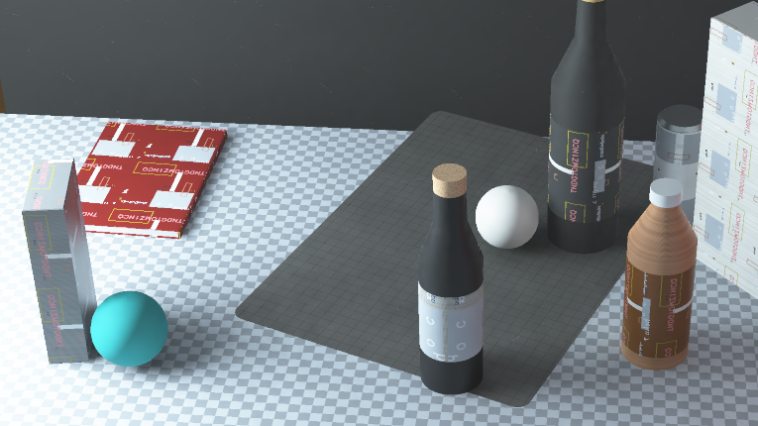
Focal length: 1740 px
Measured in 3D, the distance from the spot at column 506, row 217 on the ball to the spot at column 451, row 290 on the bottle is 0.24 meters.
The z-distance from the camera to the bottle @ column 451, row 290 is 1.57 meters.
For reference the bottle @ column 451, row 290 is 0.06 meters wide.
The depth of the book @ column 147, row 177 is 1.98 meters.
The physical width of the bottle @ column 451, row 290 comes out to 0.06 meters.
